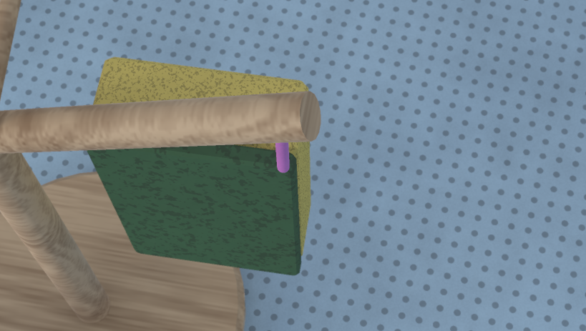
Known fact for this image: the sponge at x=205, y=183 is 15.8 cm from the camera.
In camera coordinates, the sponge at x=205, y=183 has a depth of 15.8 cm.
